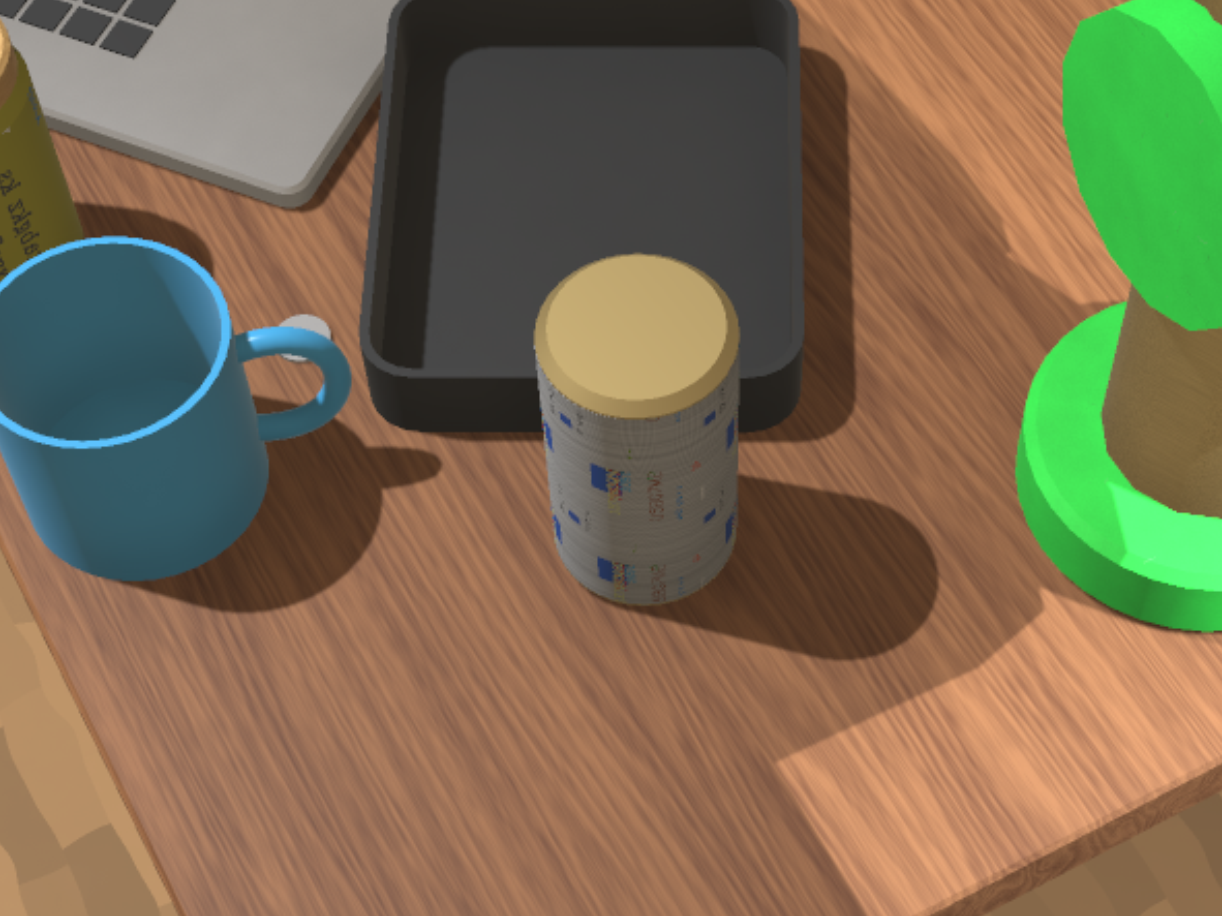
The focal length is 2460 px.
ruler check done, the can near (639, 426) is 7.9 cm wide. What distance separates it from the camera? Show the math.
Physical span ≈ 7.9 cm (given)
Opposite edges: (544, 430), (737, 430)
Span in pixels = 737 - 544 = 193 px
Depth = focal length · physical span / span in pixels = 2460 · 7.9 / 193 = 100.7 cm
